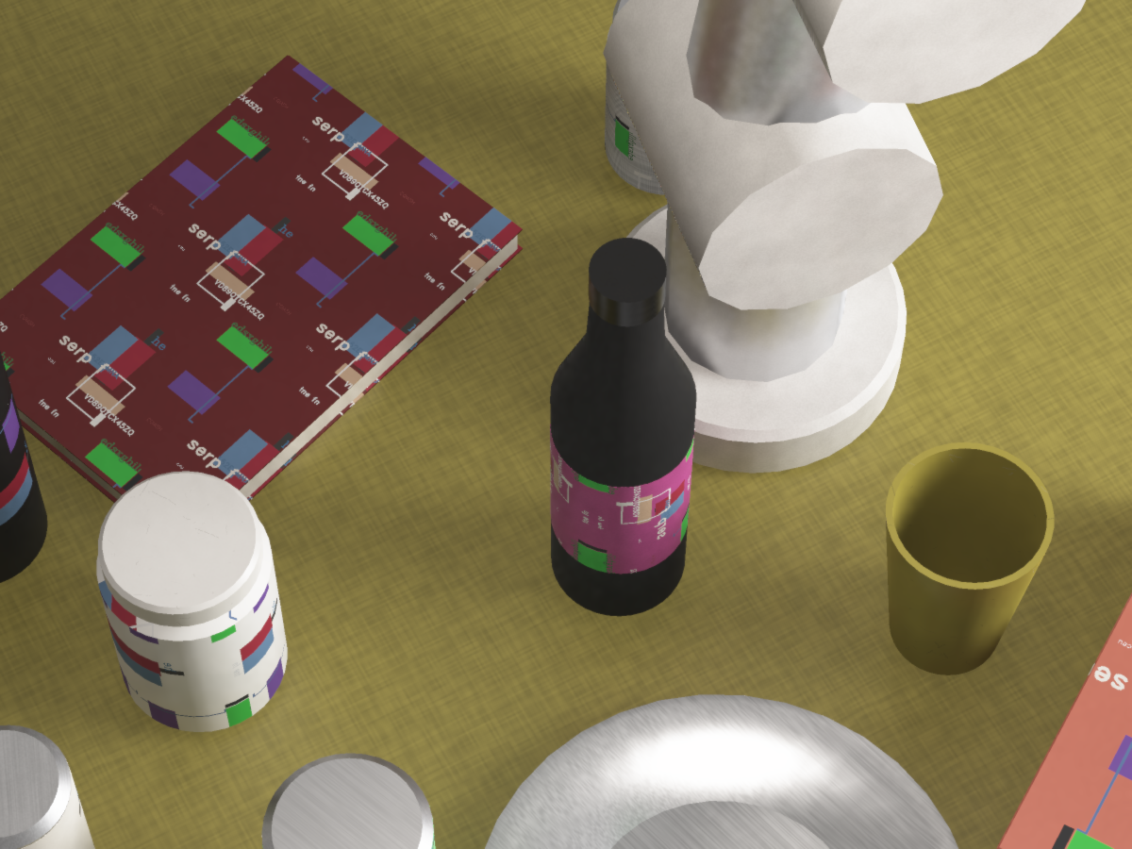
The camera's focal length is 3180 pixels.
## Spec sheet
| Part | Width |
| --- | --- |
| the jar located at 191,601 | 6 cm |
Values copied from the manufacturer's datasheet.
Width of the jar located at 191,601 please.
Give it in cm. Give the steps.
Actual span ≈ 6.0 cm (as stated)
Answer: 6.0 cm
